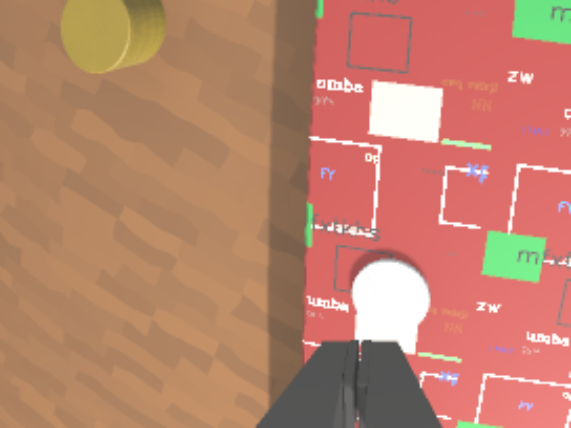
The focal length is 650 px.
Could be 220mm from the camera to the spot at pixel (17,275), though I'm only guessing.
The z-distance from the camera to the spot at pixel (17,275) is 296mm.
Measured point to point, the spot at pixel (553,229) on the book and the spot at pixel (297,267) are 97mm apart.
